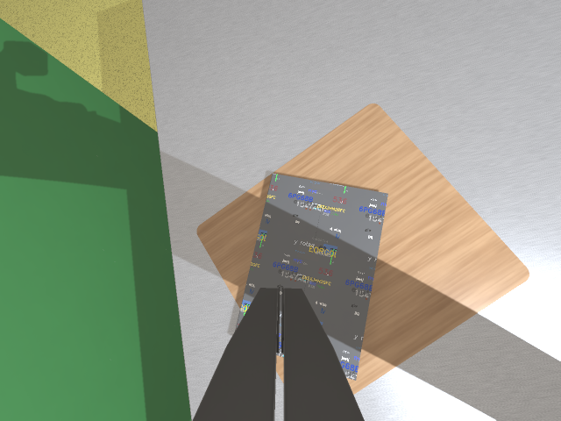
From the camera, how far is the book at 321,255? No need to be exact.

roughly 0.32 metres

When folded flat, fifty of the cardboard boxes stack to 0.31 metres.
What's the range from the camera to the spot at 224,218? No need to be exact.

roughly 0.36 metres

